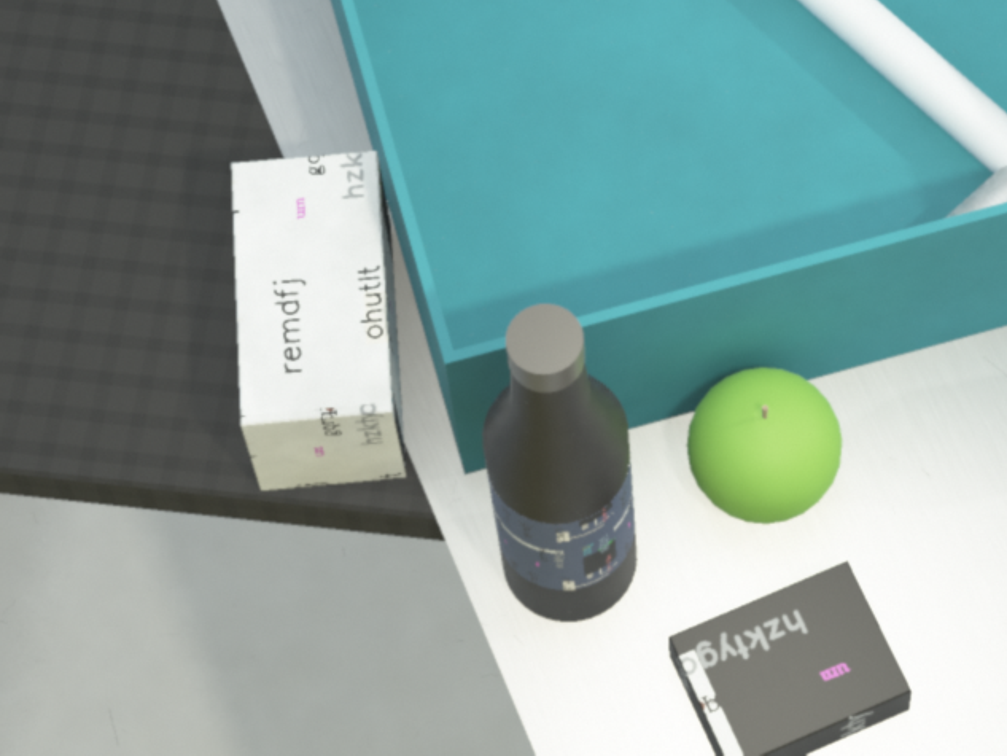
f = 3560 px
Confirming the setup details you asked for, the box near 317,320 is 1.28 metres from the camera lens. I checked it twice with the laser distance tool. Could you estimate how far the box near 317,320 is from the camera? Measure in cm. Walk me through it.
Depth ≈ 128.0 cm (from the question)
No estimate is needed, so the answer is 128.0 cm.
